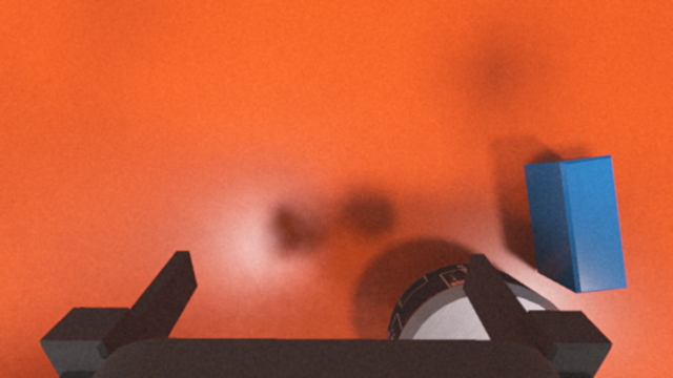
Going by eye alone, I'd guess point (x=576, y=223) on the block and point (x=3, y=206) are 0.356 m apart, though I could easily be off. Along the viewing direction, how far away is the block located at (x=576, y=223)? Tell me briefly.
It's roughly 0.126 m from the lens.

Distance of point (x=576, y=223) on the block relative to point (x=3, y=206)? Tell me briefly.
Around 0.312 m.

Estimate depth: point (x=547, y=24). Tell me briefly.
0.153 m or so.

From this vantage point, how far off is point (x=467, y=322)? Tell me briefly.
It's about 0.128 m away.

